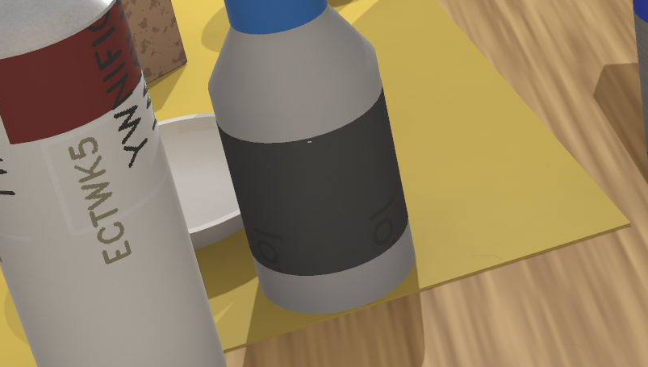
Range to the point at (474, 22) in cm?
Approximately 62.7 cm
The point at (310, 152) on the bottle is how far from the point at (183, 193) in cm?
Approximately 11.6 cm
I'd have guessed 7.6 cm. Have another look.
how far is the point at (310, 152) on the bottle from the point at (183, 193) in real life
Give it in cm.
Approximately 11.6 cm
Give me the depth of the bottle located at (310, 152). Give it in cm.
Approximately 43.6 cm
